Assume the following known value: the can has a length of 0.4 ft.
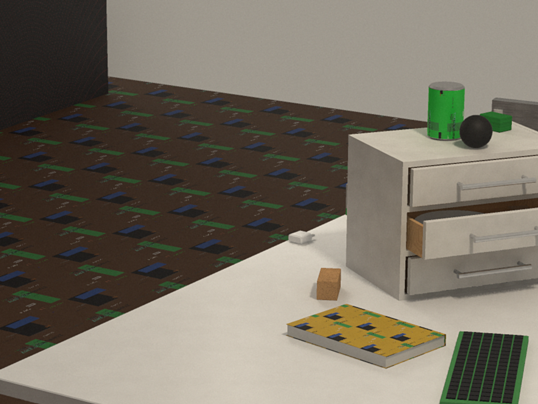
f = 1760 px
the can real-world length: 0.4 ft
